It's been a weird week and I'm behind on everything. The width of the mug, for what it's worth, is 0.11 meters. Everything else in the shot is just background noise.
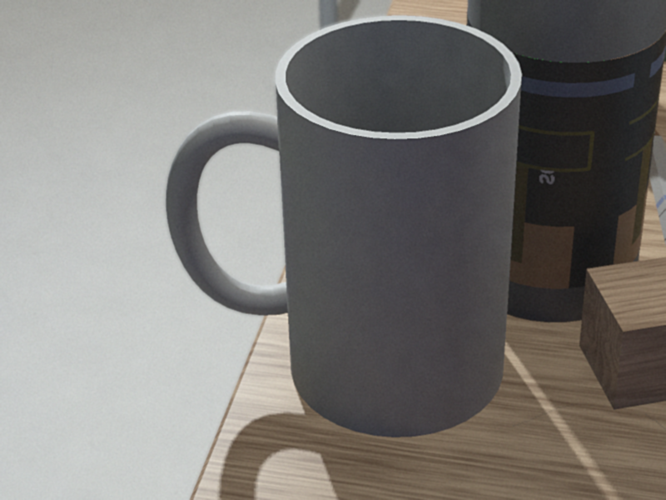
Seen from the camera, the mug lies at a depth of 0.425 meters.
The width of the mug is 0.11 meters.
